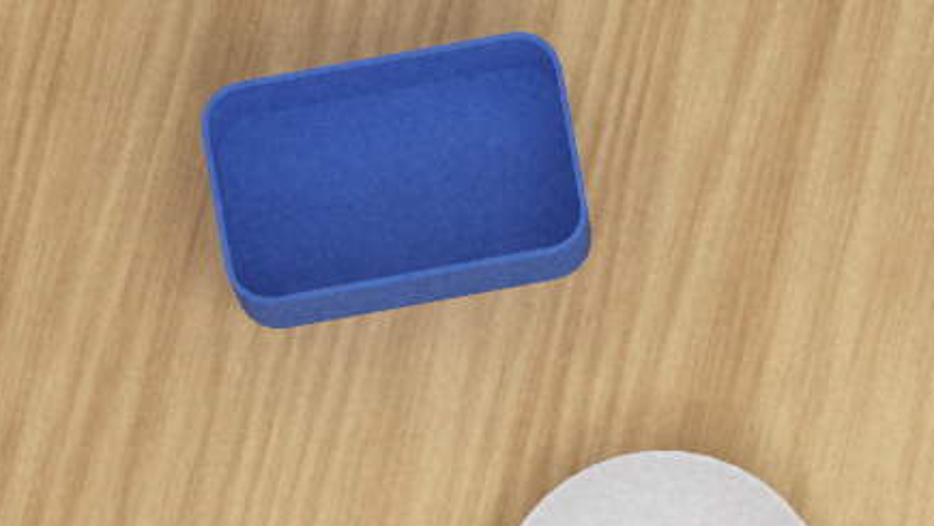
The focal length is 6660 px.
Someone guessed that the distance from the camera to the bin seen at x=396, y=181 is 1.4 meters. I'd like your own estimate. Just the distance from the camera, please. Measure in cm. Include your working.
Physical size ≈ 12.4 cm
Edges: (374, 59), (418, 304)
Size in the image = √((418 - 374)² + (304 - 59)²) = 249 px
Depth = focal length · physical size / size in the image = 6660 · 12.4 / 249 = 331.7 cm
